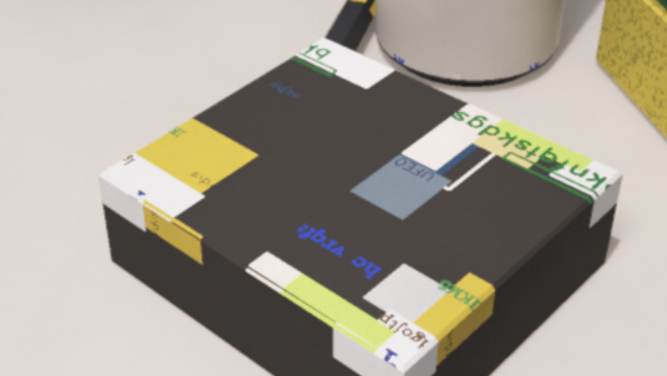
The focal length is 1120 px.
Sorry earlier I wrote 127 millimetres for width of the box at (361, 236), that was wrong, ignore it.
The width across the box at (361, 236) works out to 88 millimetres.
